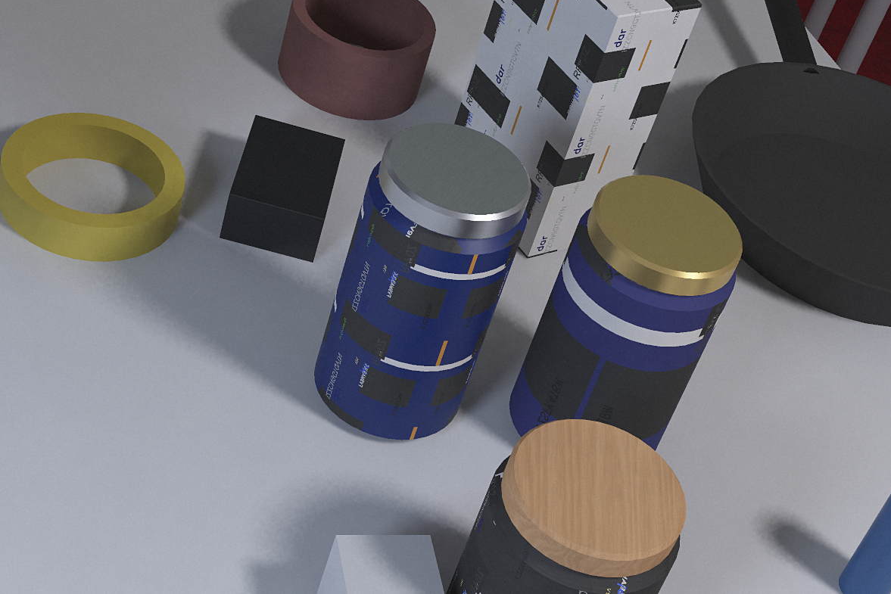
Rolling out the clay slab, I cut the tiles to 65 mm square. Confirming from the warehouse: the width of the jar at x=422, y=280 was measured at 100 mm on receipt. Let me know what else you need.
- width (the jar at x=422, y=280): 100 mm.
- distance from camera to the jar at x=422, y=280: 1095 mm.
